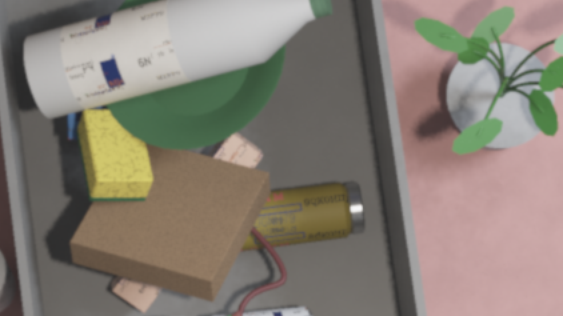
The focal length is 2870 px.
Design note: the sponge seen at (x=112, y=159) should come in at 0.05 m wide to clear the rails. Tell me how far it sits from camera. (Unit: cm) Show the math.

Actual size ≈ 6.7 cm
Endpoints: (81, 161), (146, 149)
Size in the image = √((146 − 81)² + (161 − 149)²) = 66 px
Distance = focal length × actual size / size in the image = 2870 × 6.7 / 66 = 291.3 cm
